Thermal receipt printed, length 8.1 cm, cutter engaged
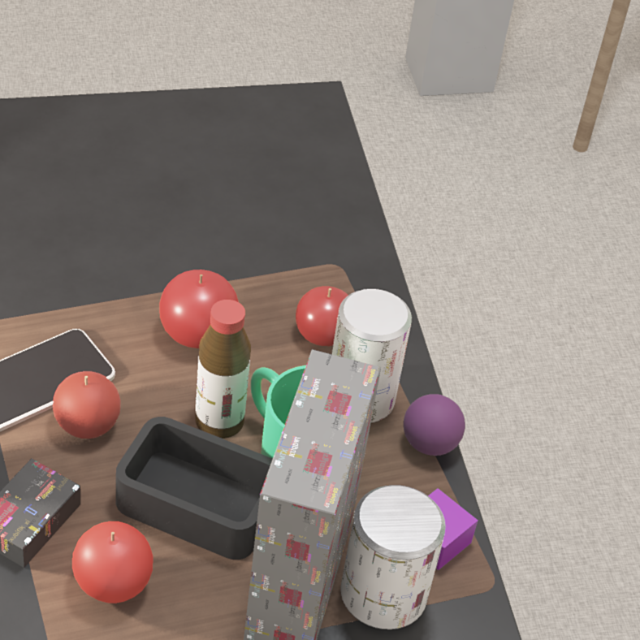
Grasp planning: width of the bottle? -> 4.5 cm
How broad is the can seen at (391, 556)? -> 7.1 cm
